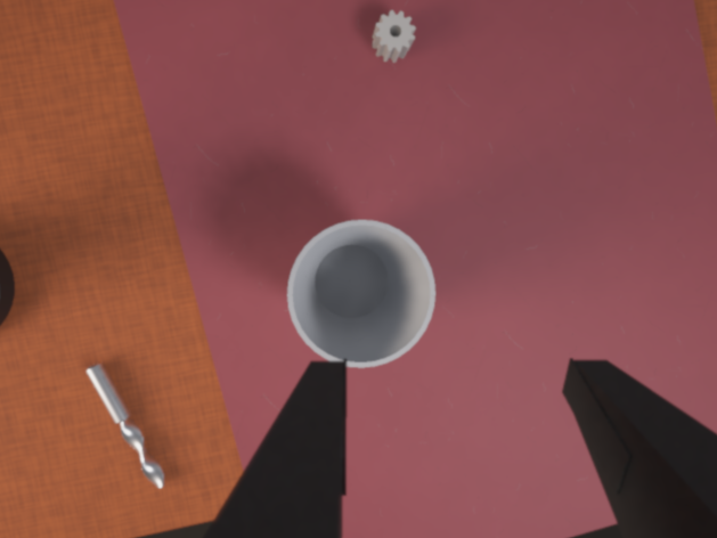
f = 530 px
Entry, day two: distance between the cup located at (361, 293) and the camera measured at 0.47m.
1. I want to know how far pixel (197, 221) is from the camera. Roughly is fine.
Approximately 0.46m
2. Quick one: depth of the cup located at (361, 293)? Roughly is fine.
0.47m
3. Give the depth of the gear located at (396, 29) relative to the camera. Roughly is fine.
Approximately 0.44m
